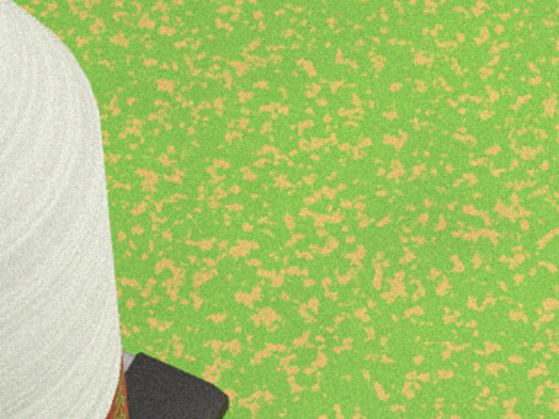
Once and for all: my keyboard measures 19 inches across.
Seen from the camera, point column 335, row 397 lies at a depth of 25 inches.
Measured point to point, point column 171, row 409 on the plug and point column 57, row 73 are 10 inches apart.
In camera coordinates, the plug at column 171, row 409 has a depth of 24 inches.
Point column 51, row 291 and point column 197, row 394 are 9 inches apart.
